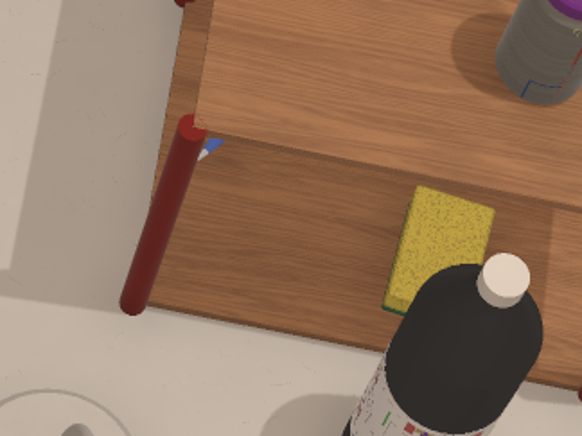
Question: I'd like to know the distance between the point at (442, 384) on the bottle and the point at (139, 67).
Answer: 1.4 feet

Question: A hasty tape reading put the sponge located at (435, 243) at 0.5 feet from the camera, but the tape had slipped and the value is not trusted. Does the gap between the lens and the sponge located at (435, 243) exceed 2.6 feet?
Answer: yes

